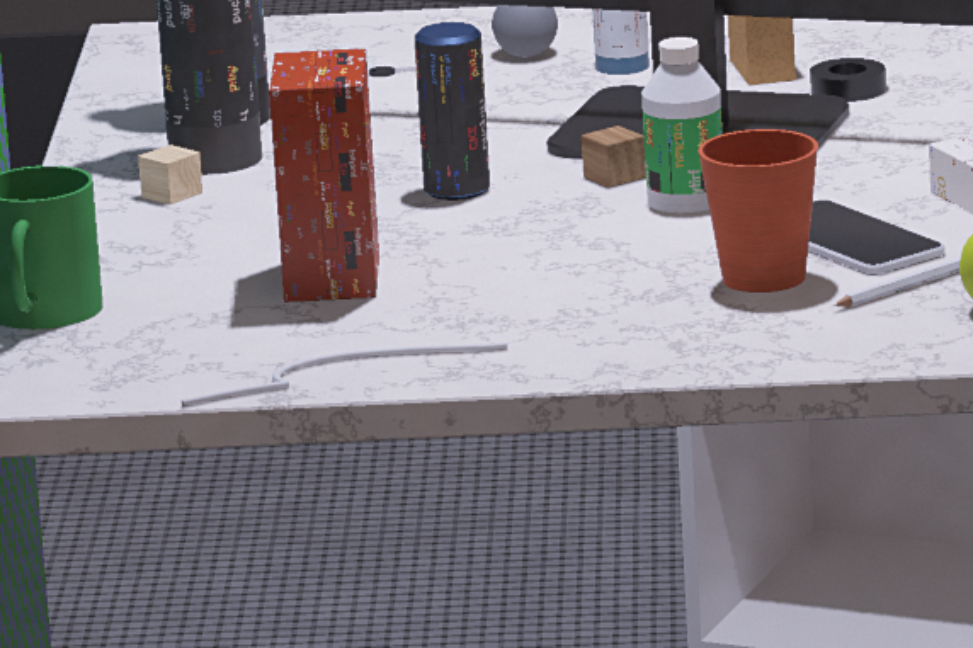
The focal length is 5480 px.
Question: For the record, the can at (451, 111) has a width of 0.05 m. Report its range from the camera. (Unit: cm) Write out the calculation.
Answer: Real size = 5.0 cm (as stated)
Endpoints: (418, 113), (484, 109)
Apparent size = √((484 - 418)² + (113 - 109)²) = 66 px
Distance from the camera = focal length × real size / apparent size = 5480 × 5.0 / 66 = 415.2 cm
